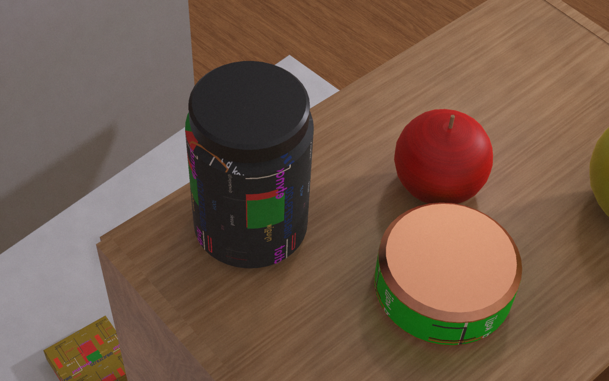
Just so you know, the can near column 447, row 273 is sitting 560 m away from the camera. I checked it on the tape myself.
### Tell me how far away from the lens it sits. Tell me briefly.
560 m can't be right. It looks like about 562 mm.

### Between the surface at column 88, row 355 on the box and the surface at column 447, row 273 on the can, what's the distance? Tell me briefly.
roughly 642 mm

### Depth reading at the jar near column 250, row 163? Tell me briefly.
Maybe 522 mm.

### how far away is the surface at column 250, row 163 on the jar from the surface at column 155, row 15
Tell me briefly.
~1082 mm

